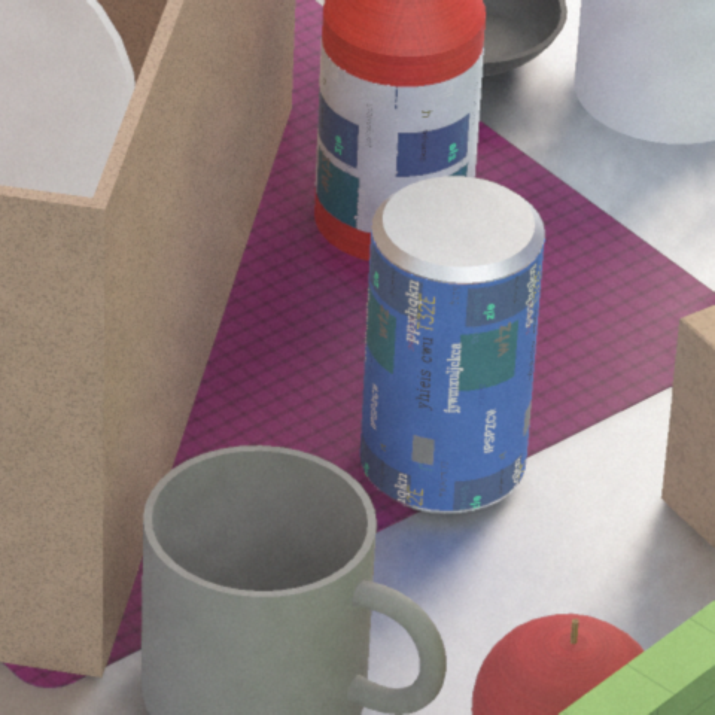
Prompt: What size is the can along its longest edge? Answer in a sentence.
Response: The longest visible dimension of the can is 0.4 ft.

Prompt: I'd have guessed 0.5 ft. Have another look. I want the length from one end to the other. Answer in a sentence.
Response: The span of the can along its longest direction is 0.4 ft.

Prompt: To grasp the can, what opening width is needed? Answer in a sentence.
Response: The can has a width of 0.2 ft.

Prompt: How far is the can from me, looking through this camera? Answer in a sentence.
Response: The can has a depth from the camera of 5.8 ft.

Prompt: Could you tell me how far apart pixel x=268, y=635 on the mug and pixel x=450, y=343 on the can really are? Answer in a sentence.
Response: Measured point to point, pixel x=268, y=635 on the mug and pixel x=450, y=343 on the can are 0.5 ft apart.

